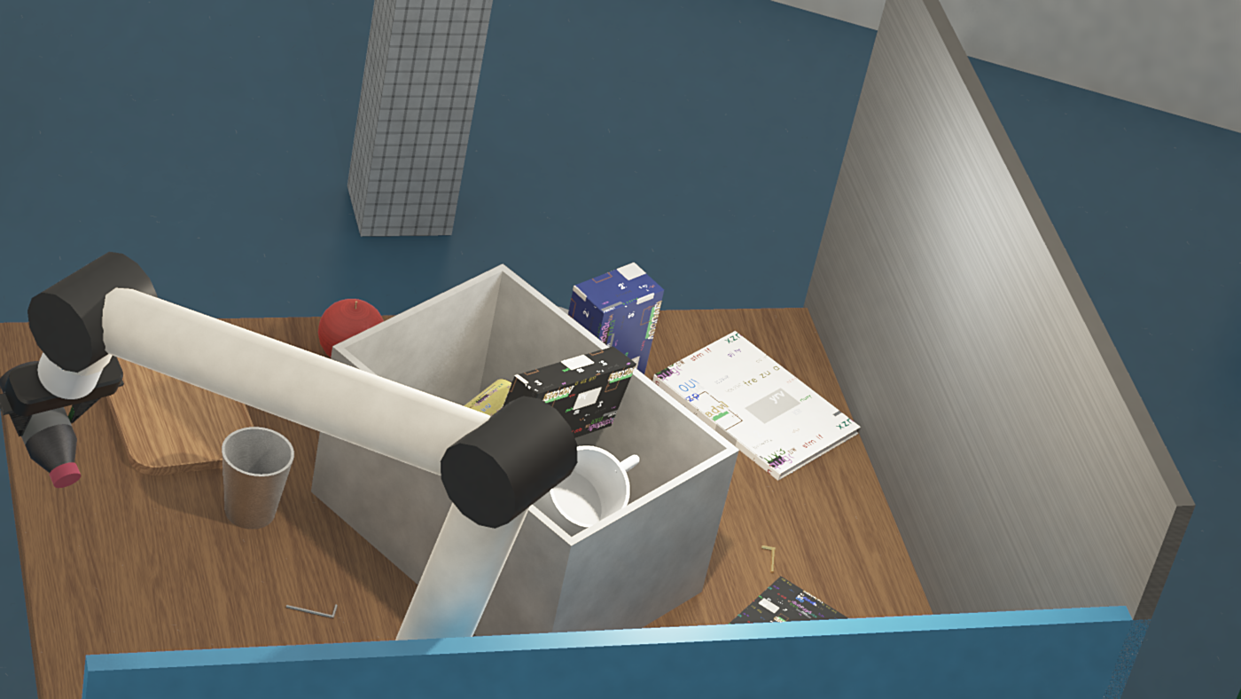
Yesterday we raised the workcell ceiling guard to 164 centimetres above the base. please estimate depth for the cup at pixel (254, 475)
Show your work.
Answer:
Physical size ≈ 11.1 cm
Opposite edges: (234, 523), (265, 429)
Size in the image = sqrt((265 - 234)^2 + (523 - 429)^2) = 99 px
Focal length ≈ 3250 px
Depth = focal length * physical size / size in the image = 3250 * 11.1 / 99 = 364.4 cm
